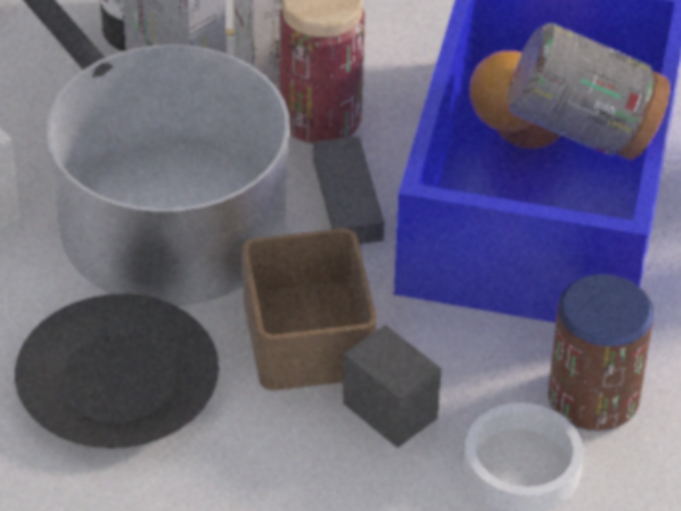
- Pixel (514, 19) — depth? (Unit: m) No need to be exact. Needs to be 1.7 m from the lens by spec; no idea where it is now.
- 2.1 m
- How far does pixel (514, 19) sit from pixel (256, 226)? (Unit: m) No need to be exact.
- 0.3 m
